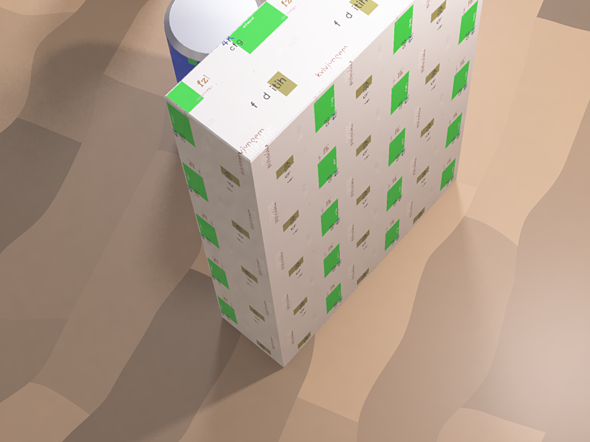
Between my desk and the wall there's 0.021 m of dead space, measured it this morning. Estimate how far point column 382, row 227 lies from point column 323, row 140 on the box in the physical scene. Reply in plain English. ~0.193 m
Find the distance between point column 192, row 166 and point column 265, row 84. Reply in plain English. It's about 0.073 m.
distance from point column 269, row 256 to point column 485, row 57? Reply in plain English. My estimate is 0.331 m.
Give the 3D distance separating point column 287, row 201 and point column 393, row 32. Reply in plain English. That's roughly 0.103 m.
